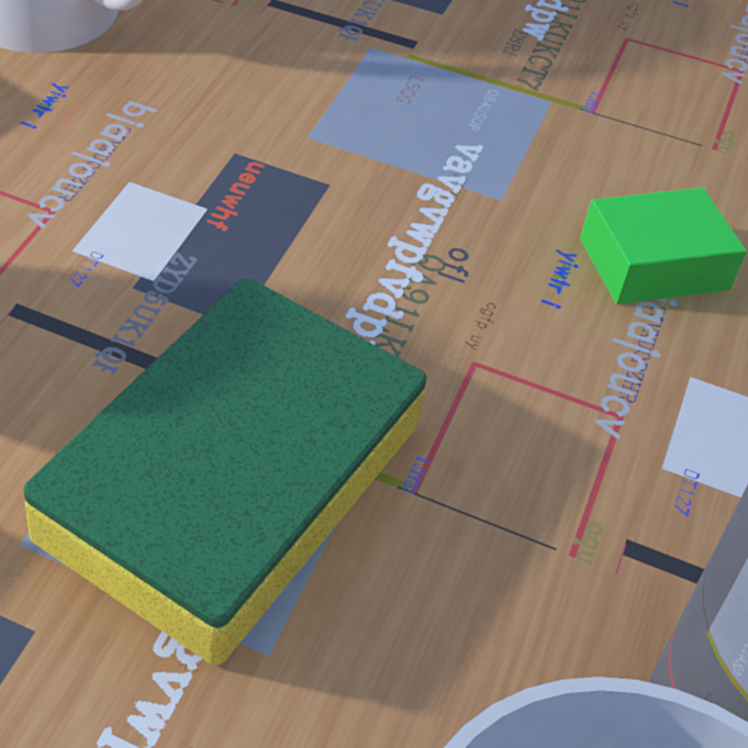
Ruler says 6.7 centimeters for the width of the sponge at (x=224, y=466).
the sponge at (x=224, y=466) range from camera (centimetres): 35
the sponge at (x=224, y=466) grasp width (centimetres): 6.7
